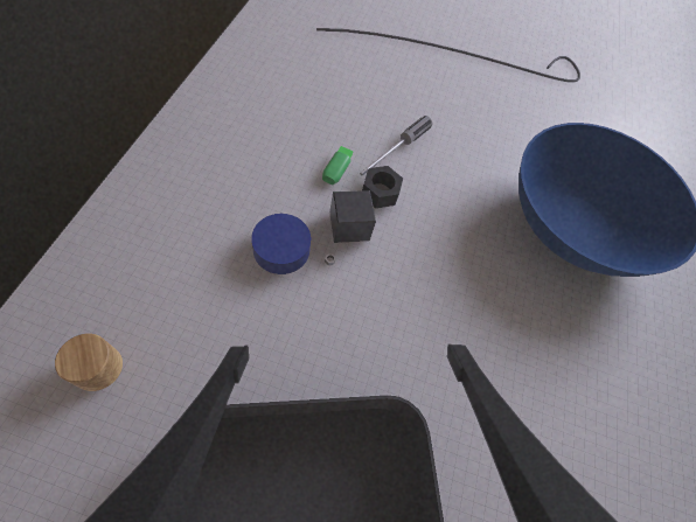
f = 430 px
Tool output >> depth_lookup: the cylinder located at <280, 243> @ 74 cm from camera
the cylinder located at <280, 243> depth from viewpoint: 74 cm
